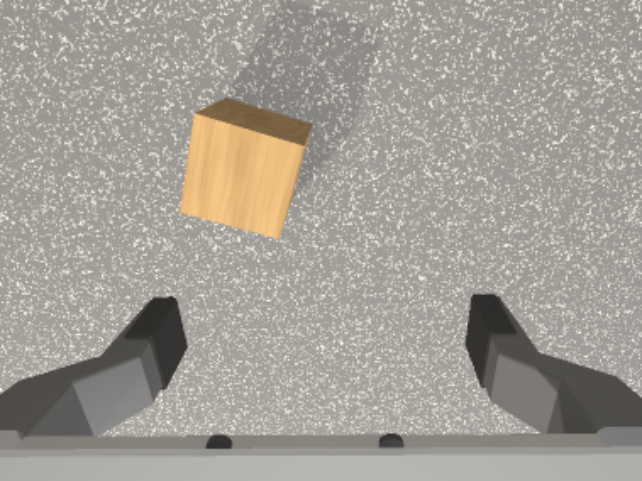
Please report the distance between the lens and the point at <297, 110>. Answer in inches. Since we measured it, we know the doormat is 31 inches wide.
9
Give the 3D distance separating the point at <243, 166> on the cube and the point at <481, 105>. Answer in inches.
6
